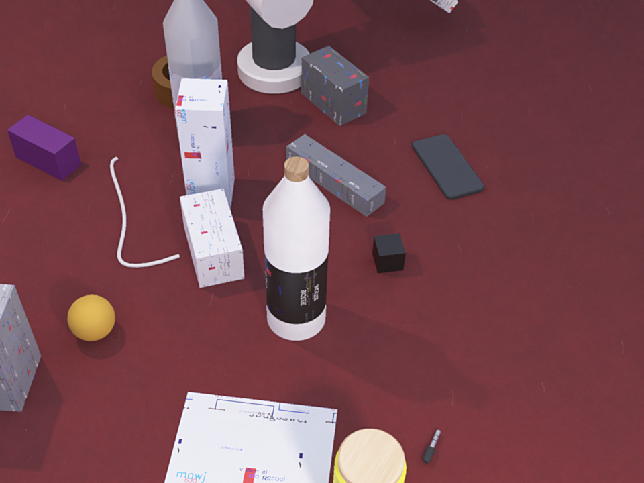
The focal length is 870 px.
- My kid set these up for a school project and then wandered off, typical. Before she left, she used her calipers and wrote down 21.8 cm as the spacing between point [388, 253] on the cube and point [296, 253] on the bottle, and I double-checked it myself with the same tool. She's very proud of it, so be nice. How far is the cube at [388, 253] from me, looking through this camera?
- 118.1 cm
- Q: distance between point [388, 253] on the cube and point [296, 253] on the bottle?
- 21.8 cm
